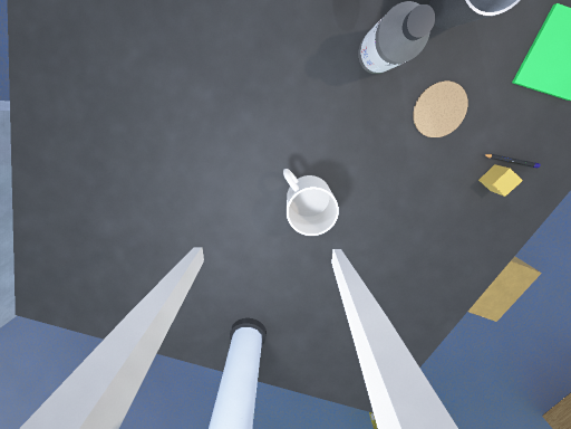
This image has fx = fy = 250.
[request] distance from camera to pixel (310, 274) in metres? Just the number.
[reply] 0.563
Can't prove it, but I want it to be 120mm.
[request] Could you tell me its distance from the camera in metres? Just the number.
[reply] 0.563
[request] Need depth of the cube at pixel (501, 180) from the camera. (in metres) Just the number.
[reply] 0.441
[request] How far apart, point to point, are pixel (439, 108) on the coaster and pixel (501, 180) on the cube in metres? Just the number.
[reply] 0.169
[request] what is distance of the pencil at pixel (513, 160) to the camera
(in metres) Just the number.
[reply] 0.456
